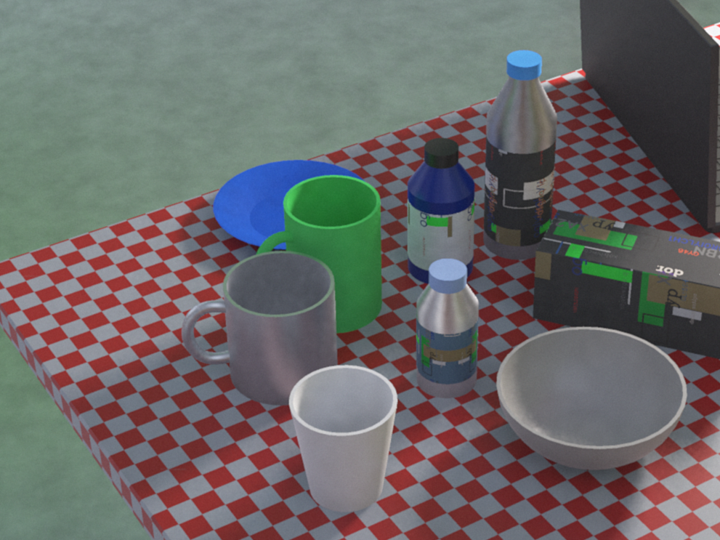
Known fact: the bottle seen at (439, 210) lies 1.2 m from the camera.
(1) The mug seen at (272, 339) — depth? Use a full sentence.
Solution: Measured from the camera, the mug seen at (272, 339) is 1.1 m away.
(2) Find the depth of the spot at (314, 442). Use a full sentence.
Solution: The camera is separated from the spot at (314, 442) by 1.01 m.
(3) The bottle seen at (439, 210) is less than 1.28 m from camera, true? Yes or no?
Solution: Yes.
